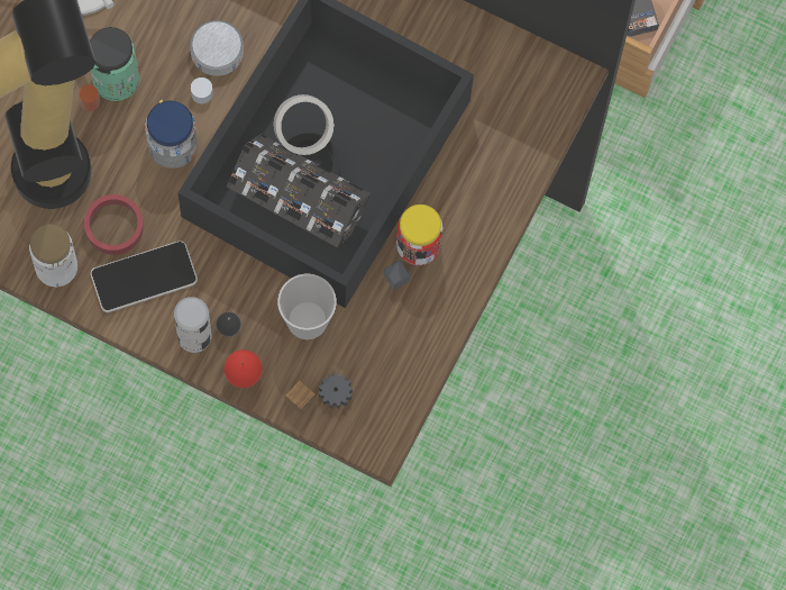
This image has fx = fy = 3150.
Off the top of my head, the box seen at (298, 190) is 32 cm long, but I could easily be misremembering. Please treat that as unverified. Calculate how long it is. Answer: My estimate is 21 cm.
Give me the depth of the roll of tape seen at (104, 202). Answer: The depth is 498 cm.
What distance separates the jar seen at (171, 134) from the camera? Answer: Roughly 491 cm from the viewpoint.
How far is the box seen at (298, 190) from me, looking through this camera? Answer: I'd say 489 cm.
